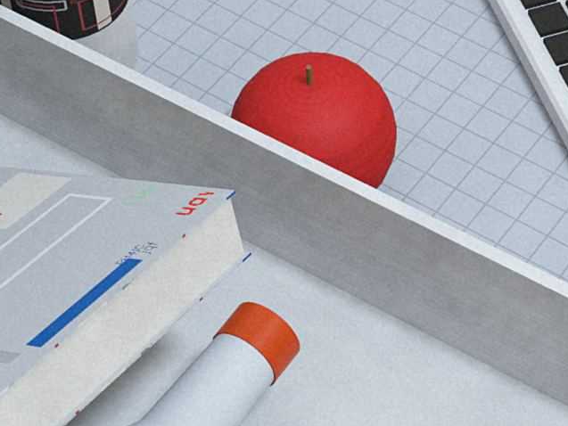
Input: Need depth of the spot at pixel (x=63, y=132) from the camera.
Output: It's roughly 87.7 cm from the lens.
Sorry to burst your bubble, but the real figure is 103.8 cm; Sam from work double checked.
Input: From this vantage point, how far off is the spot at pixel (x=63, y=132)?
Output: It's 103.8 cm.
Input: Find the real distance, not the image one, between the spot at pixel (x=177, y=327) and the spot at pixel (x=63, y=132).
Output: I get 13.4 cm.
